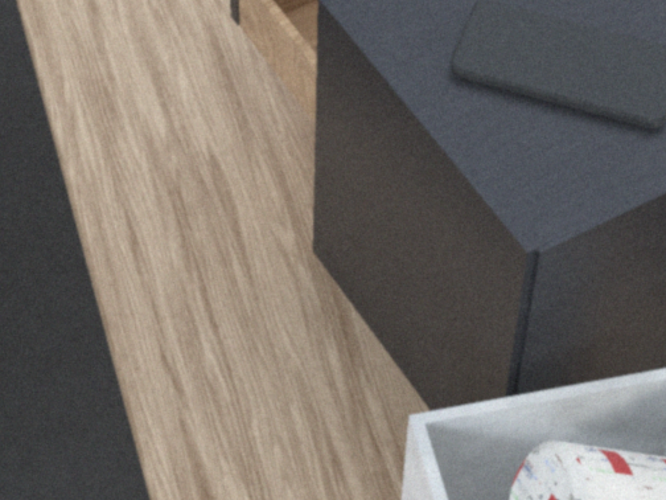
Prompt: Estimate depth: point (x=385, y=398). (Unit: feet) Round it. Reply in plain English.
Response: Around 5 feet.

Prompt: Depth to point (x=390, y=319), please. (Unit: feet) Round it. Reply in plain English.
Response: Point (x=390, y=319) sits about 5 feet away.

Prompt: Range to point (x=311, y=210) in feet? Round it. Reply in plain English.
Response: The camera is 5 feet from point (x=311, y=210).

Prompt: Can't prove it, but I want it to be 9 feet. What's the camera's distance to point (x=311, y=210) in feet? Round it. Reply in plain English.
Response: 5 feet, roughly.

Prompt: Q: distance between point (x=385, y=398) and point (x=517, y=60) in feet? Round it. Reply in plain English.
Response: Approximately 1 foot.

